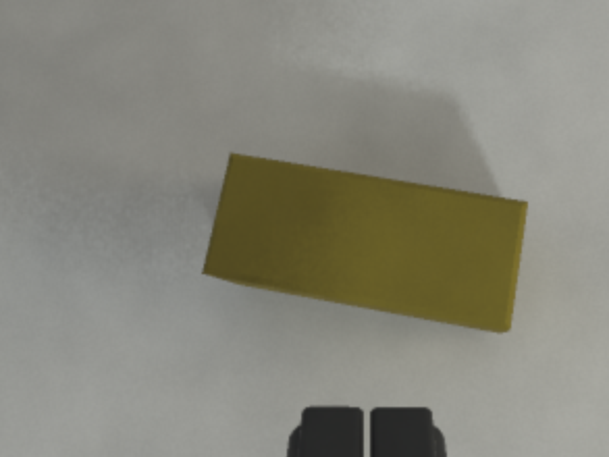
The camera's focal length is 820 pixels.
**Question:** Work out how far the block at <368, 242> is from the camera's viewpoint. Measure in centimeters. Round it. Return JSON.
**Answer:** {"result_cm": 18}

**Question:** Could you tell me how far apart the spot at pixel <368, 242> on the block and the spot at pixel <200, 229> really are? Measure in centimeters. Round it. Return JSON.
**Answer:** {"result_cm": 6}

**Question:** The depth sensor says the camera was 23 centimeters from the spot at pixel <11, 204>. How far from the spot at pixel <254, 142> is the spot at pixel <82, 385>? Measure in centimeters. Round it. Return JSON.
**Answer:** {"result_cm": 8}

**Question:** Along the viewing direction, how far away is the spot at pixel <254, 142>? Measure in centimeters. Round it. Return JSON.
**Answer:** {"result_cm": 22}

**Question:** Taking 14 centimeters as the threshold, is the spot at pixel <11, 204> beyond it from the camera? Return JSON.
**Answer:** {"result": true}

